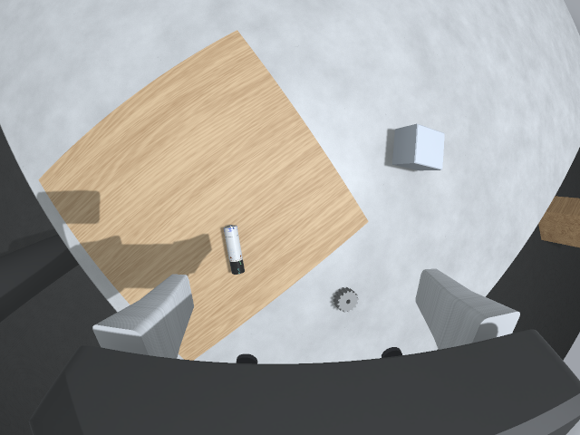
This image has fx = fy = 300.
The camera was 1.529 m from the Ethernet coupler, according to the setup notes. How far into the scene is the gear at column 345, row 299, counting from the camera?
Approximately 0.341 m
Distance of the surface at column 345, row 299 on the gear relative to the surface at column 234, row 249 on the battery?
Approximately 0.146 m
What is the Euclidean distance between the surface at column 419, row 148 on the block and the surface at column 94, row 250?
Approximately 0.375 m
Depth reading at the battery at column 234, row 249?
Approximately 0.298 m
